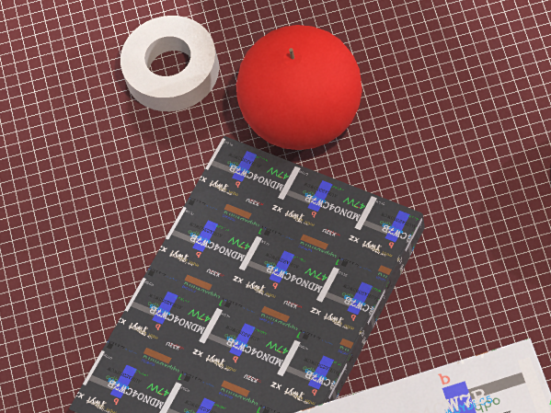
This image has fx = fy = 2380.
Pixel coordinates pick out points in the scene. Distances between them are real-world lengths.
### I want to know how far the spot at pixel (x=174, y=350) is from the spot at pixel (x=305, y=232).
I get 0.4ft.

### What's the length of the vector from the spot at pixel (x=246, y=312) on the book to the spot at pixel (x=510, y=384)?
It comes to 0.9ft.

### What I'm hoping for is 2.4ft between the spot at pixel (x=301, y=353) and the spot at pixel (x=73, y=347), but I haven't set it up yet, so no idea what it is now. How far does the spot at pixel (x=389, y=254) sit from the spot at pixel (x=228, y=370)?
I get 0.4ft.

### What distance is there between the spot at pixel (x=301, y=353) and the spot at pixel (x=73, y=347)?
Straight line: 0.5ft.

